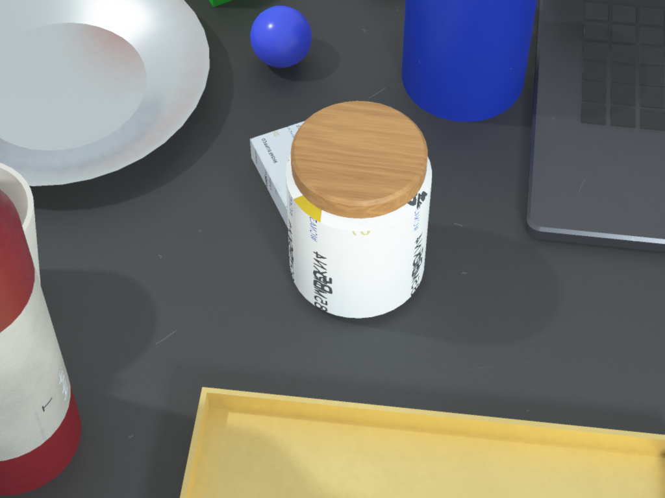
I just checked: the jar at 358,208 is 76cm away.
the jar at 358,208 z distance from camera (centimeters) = 76
